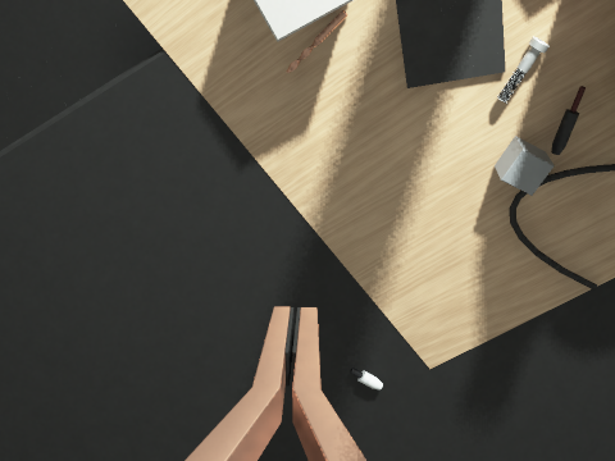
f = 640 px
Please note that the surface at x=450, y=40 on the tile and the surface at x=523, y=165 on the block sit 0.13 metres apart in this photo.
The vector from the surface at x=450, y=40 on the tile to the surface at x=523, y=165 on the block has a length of 0.13 metres.
